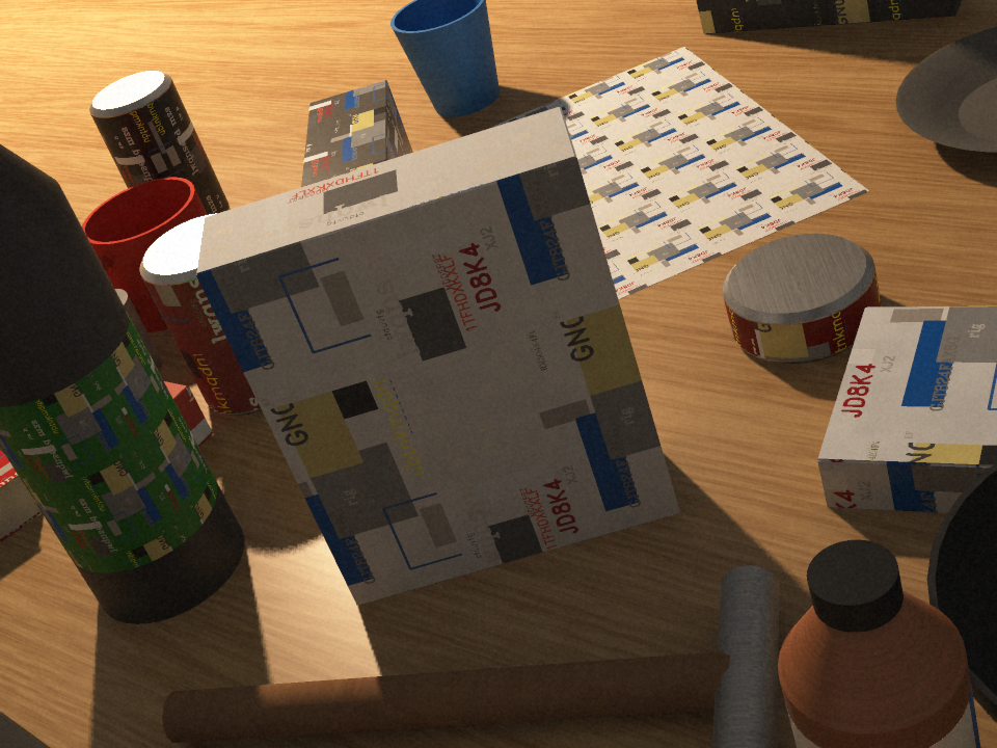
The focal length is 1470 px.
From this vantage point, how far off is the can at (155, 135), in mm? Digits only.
1096

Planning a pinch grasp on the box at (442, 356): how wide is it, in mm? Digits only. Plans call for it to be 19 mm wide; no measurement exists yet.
173

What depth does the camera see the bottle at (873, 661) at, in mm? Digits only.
486

